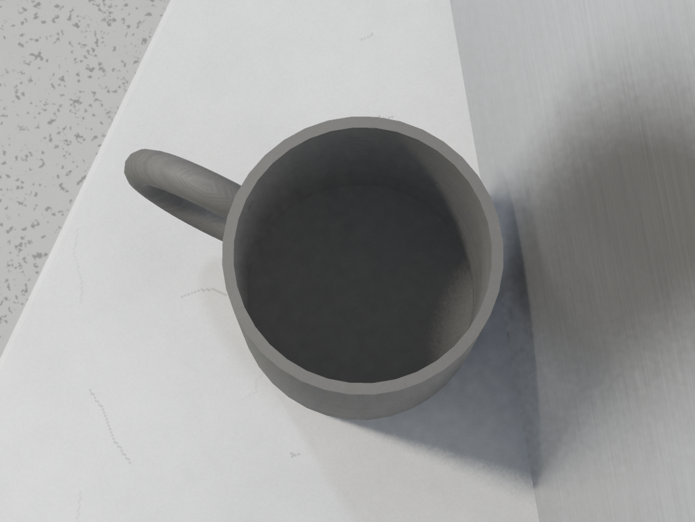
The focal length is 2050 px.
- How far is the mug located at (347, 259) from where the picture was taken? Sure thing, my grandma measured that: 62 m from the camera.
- I think there's been a mix-up: it looks like 61.8cm, not 62 m.
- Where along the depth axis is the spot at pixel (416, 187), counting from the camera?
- 60.2cm
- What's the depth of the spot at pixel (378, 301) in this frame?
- 61.6cm
